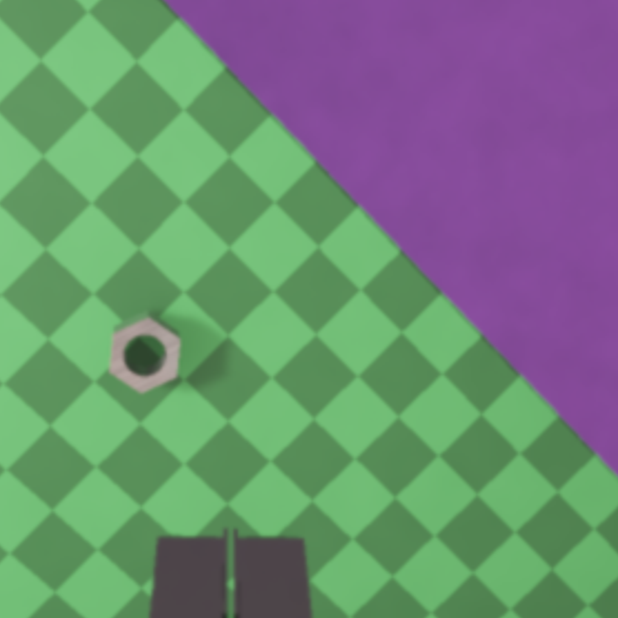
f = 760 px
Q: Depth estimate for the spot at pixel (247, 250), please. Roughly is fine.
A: Its depth is about 15 inches.
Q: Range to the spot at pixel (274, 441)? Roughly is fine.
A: Roughly 16 inches from the viewpoint.
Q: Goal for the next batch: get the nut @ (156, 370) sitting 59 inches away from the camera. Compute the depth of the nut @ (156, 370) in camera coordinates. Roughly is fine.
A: It's about 14 inches away.
